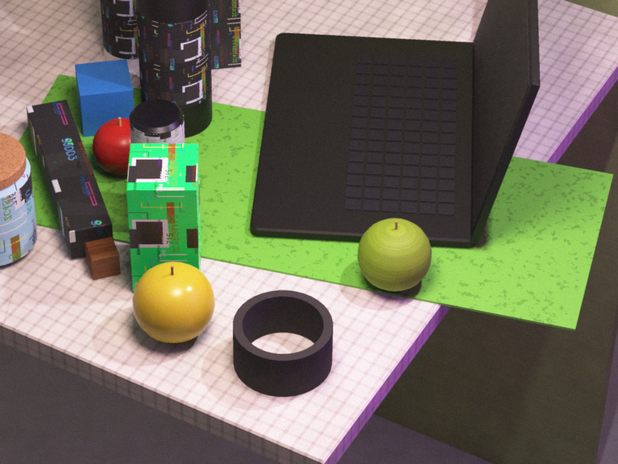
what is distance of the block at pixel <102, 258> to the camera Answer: Relative to the camera, the block at pixel <102, 258> sits at a depth of 1.94 metres.
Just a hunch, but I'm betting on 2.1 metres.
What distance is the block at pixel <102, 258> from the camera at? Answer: The depth of the block at pixel <102, 258> is 1.94 metres.
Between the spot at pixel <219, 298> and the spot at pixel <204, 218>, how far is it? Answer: In the real scene, the spot at pixel <204, 218> and the spot at pixel <219, 298> are separated by 0.12 metres, point to point.
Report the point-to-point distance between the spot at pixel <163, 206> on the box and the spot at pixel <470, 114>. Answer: Measured in 3D, the distance from the spot at pixel <163, 206> on the box to the spot at pixel <470, 114> is 0.42 metres.
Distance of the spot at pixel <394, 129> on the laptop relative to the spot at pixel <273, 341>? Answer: From the spot at pixel <394, 129> on the laptop to the spot at pixel <273, 341> it is 0.33 metres.
